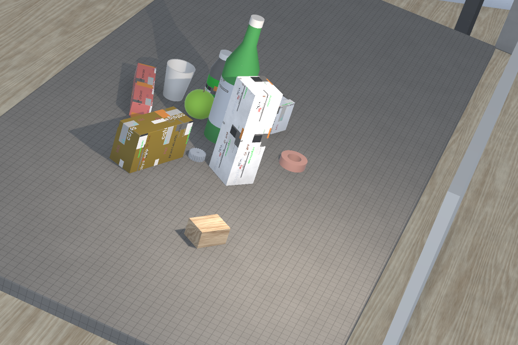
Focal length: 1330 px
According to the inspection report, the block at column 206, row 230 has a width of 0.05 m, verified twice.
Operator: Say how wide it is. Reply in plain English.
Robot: The width of the block at column 206, row 230 is 0.05 m.
